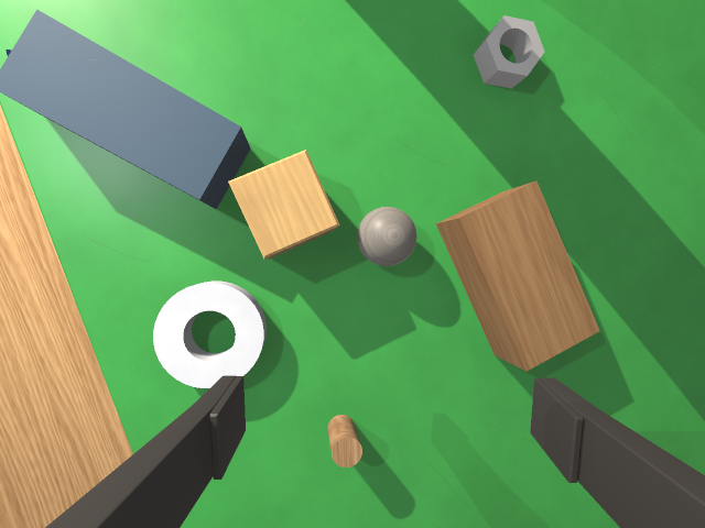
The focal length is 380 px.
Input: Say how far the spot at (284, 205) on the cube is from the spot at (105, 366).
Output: Approx. 6.5 inches.
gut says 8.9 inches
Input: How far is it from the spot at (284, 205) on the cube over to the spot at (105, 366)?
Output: Approx. 6.5 inches.
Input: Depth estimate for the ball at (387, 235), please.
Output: Approx. 9.3 inches.
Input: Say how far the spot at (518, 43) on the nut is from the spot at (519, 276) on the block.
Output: Approx. 6.8 inches.
